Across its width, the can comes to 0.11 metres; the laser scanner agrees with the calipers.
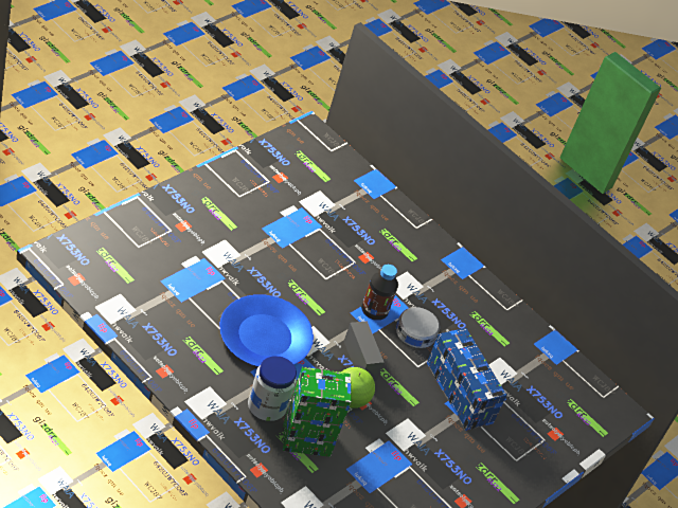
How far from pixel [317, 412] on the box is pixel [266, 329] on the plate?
0.42 metres.
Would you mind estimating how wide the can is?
0.11 metres.
